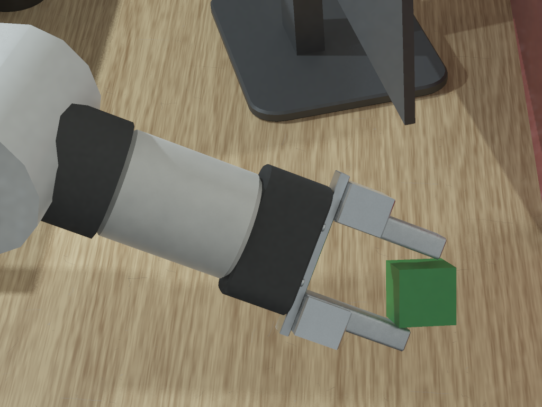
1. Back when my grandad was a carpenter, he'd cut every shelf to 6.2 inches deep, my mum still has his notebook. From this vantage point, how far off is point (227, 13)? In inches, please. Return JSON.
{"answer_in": 54.9}
